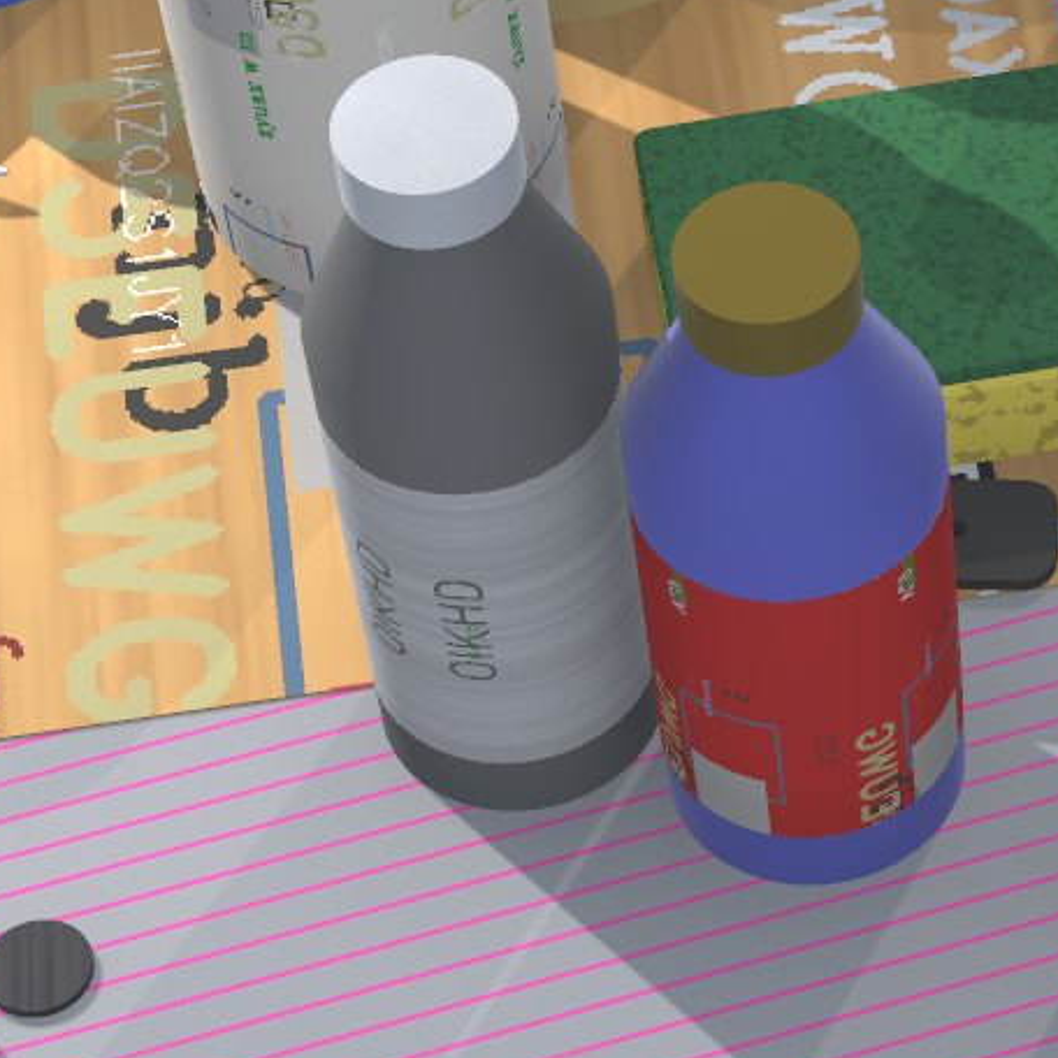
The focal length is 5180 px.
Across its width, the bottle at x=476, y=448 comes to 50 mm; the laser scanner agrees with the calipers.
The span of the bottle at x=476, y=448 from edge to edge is 50 mm.
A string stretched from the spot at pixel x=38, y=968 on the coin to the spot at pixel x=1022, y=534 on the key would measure 196 mm.
